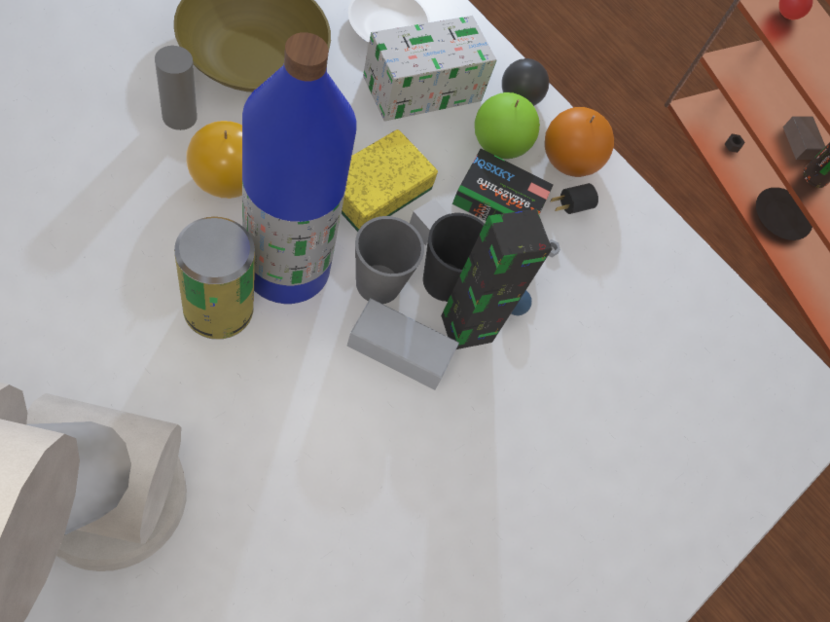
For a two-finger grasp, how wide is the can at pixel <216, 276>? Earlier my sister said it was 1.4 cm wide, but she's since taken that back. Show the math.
Distance ~ 71.7 cm
Endpoints: (178, 278), (253, 278)
Size in the image = 253 - 178 = 75 px
Focal length ~ 840 px
True size = distance * size in the image / focal length = 71.7 * 75 / 840 = 6.4 cm
